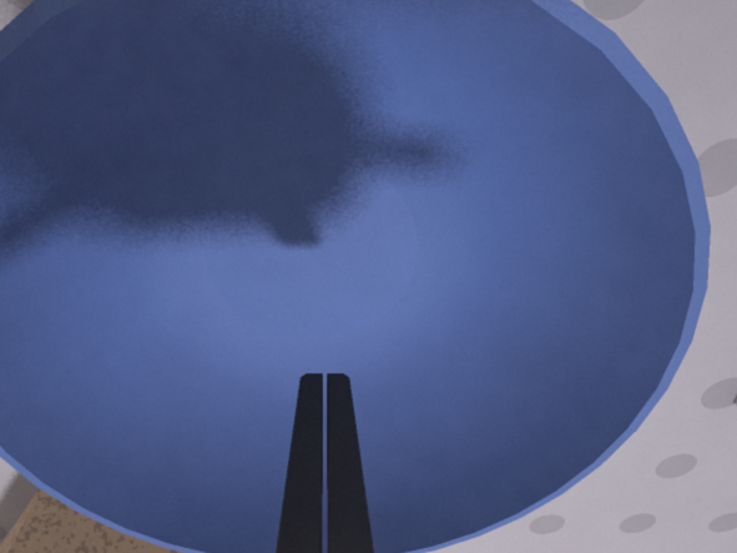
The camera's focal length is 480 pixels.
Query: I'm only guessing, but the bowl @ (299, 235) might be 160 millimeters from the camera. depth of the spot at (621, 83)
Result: about 90 millimeters
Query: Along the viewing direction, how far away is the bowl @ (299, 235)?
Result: about 165 millimeters
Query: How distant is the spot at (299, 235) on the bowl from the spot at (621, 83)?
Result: about 104 millimeters
